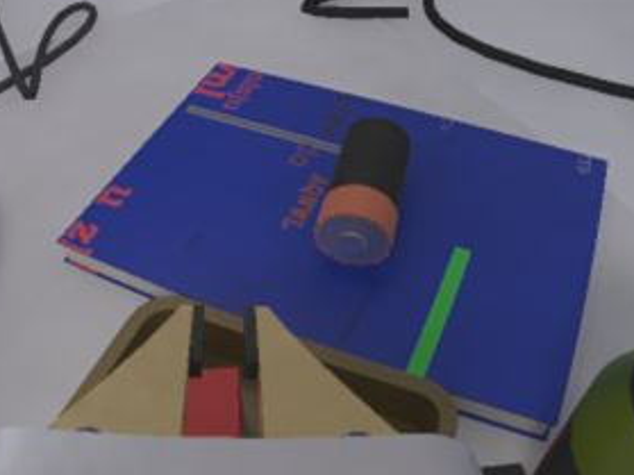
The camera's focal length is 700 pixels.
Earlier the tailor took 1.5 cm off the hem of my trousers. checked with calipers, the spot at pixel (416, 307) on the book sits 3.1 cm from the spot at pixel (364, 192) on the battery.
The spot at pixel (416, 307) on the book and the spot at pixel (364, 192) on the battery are 3.1 cm apart.
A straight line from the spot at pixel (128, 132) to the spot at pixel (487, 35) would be 14.5 cm long.
